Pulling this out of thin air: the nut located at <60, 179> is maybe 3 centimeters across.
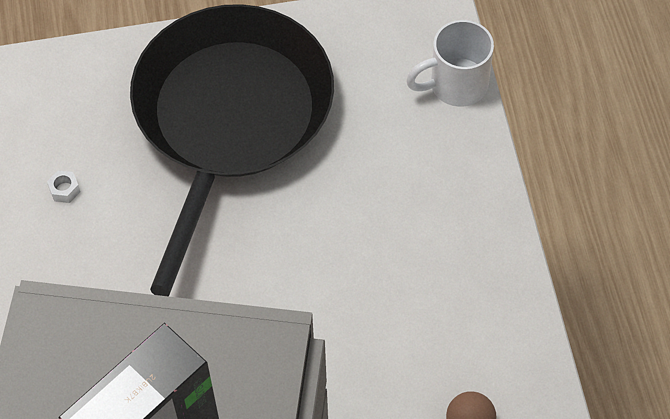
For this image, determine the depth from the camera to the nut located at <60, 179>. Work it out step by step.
True size ≈ 3.2 cm
Opposite edges: (50, 191), (76, 181)
Size in the image = √((76 - 50)² + (191 - 181)²) = 28 px
Focal length ≈ 1560 px
Distance = focal length × true size / size in the image = 1560 × 3.2 / 28 = 178.3 cm
